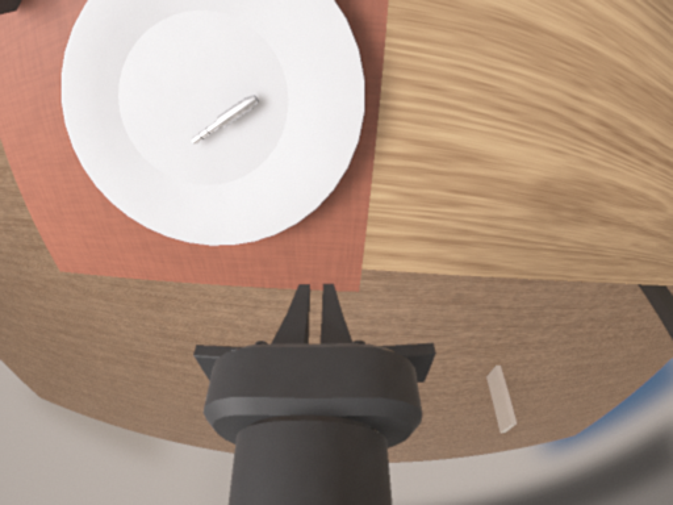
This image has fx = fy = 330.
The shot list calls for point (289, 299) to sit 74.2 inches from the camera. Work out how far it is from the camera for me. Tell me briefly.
Close to 64 inches.
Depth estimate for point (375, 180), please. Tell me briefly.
About 10.5 inches from the camera.
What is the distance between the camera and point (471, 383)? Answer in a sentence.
It's 88.6 inches away.
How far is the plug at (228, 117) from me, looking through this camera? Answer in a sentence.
It's roughly 8.5 inches from the lens.
